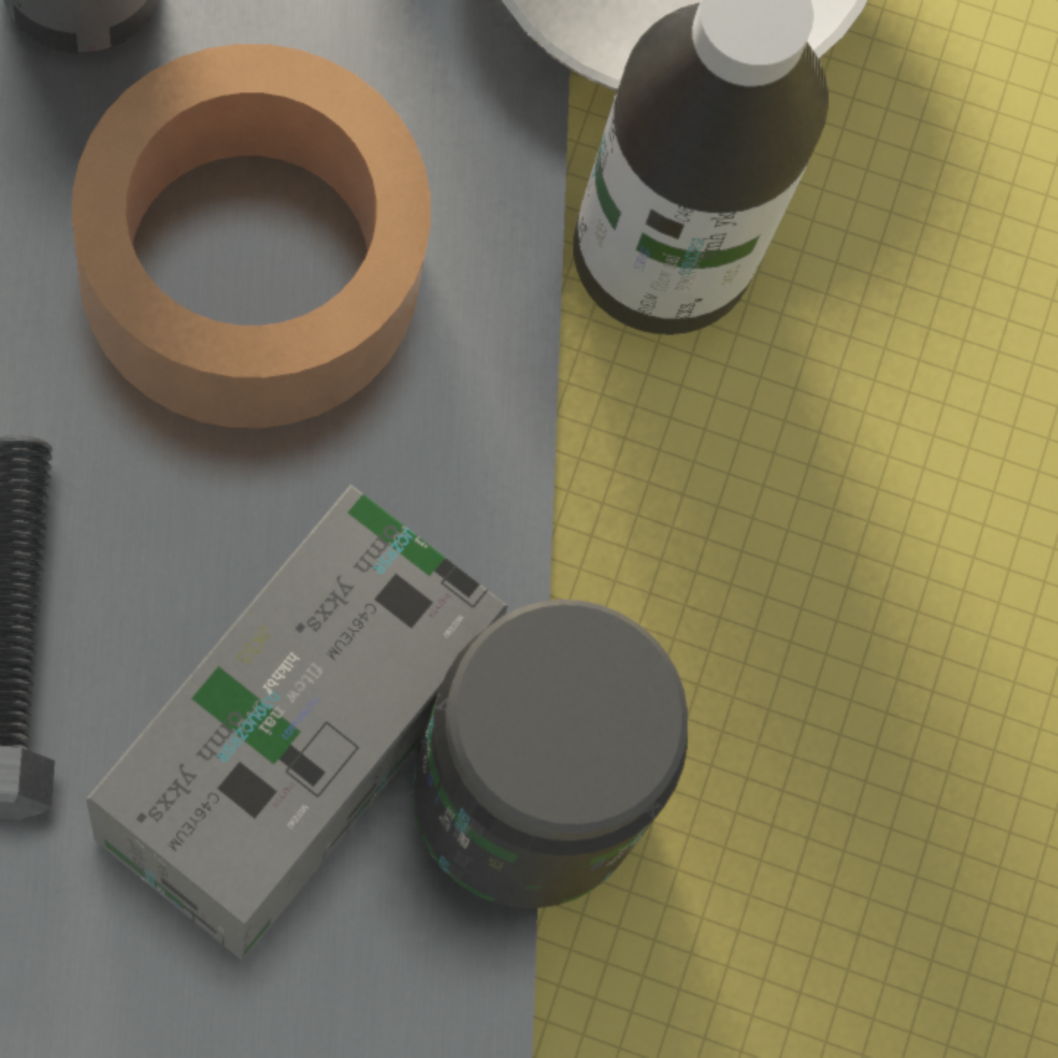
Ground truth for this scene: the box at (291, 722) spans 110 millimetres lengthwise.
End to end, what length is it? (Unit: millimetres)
The stated value is 110 millimetres.
